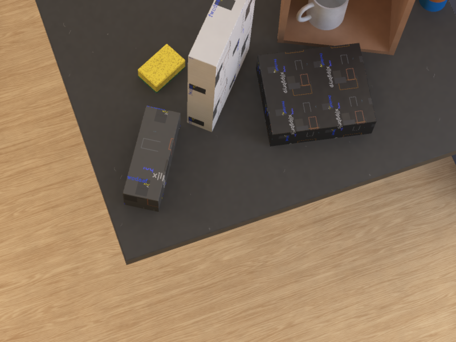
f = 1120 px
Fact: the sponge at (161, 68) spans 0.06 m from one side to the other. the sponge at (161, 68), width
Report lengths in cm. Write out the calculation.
Physical size = 6.0 cm (from the question)
Answer: 6.0 cm
